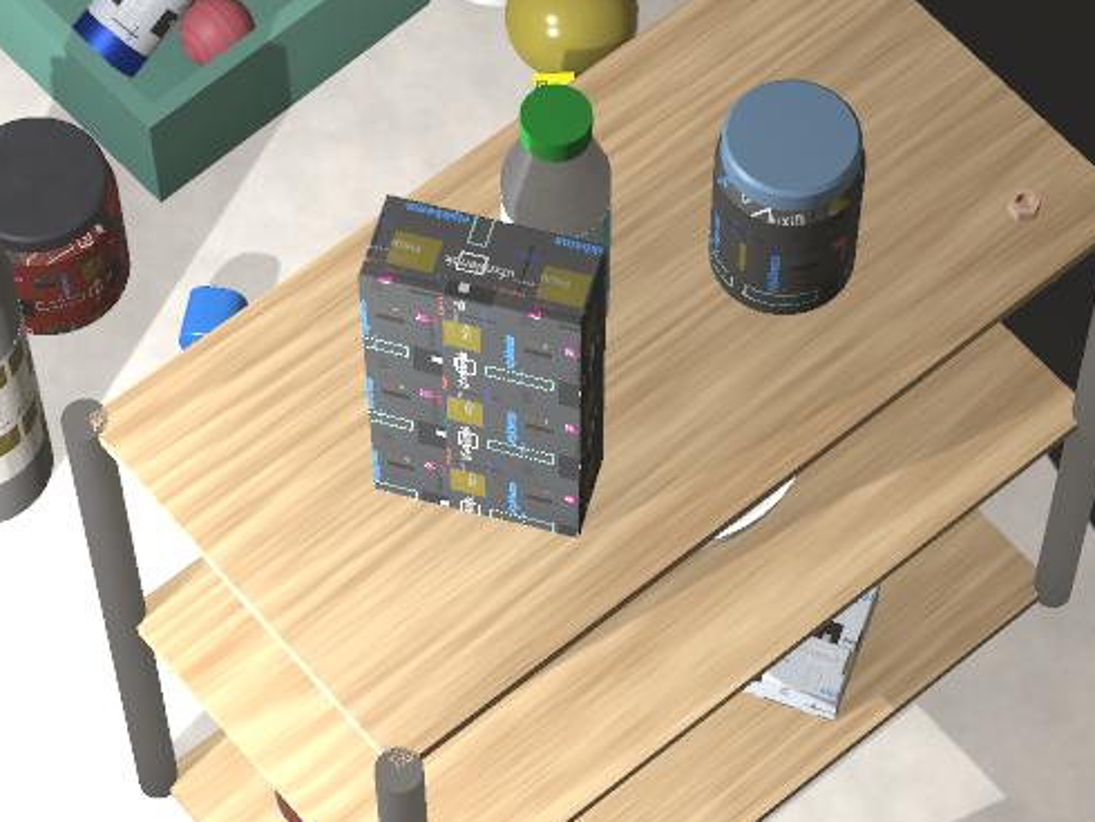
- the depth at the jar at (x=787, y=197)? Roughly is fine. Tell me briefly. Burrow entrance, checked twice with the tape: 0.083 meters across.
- The depth of the jar at (x=787, y=197) is 1.7 meters.
